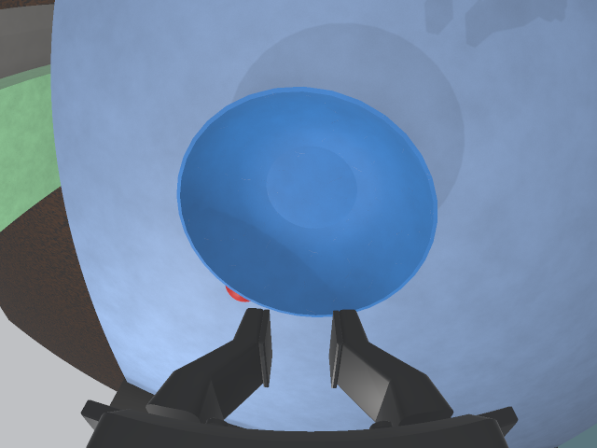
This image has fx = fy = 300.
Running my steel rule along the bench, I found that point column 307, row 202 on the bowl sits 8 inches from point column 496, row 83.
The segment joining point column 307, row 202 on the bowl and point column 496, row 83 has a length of 8 inches.
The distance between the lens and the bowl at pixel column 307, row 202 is 11 inches.
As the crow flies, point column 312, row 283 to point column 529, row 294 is 11 inches.
